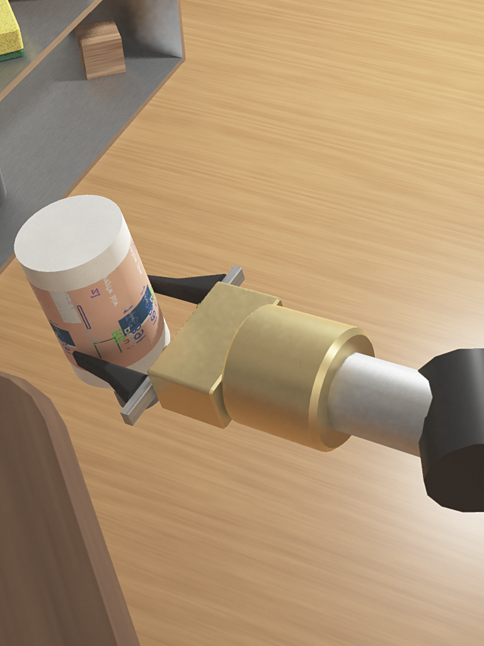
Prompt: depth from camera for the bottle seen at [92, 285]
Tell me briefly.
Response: About 61.7 centimeters from the camera.

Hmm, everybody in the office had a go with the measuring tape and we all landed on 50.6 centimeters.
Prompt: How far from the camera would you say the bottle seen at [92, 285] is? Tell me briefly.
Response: It's 50.6 centimeters away.

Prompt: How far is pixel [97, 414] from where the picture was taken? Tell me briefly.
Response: The depth is 79.3 centimeters.

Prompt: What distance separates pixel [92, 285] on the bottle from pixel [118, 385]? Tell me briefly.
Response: I get 4.6 centimeters.

